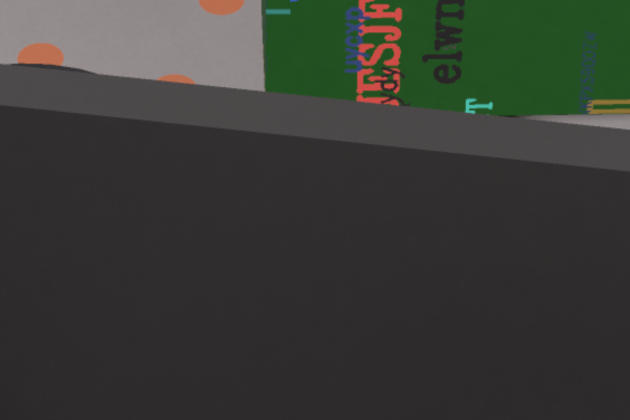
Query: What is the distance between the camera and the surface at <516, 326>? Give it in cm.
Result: 64.3 centimeters
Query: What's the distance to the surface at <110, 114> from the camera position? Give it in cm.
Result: 62.5 centimeters
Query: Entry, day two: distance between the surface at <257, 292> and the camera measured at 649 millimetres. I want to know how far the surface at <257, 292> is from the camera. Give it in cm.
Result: 64.9 centimeters
